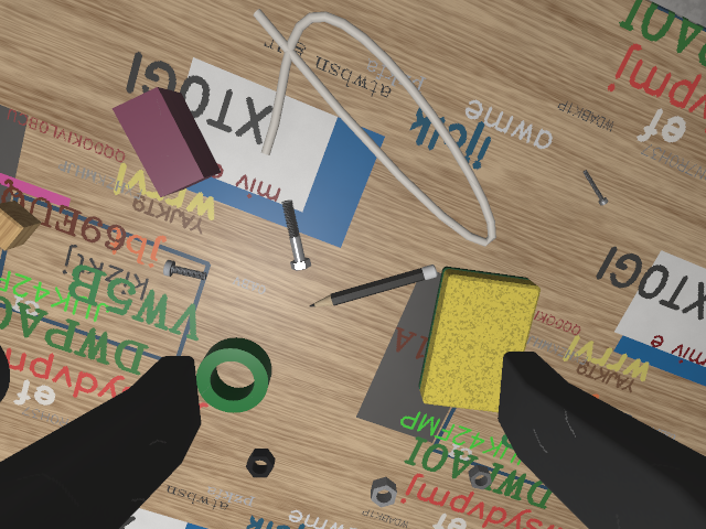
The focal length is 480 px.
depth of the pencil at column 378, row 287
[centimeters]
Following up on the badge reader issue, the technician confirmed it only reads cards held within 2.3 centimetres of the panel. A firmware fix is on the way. about 34 centimetres
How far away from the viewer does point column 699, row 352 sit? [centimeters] about 36.9 centimetres
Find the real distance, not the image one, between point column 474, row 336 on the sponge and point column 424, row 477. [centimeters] about 14.1 centimetres
